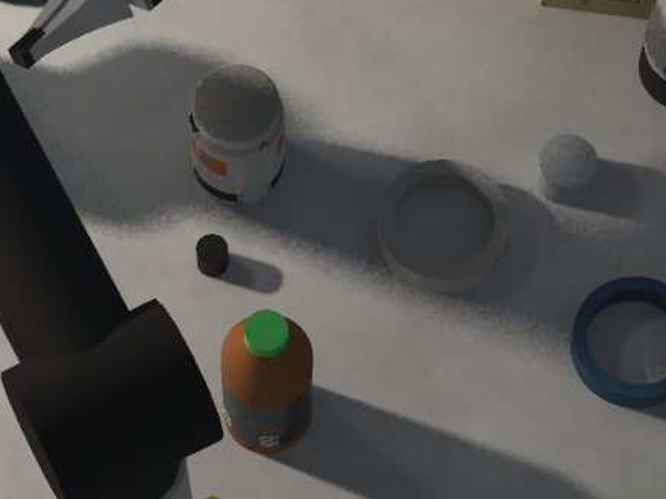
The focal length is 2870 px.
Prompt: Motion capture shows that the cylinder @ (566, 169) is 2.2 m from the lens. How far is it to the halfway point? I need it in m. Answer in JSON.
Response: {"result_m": 1.1}

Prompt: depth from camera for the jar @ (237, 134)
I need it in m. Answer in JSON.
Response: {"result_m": 2.1}

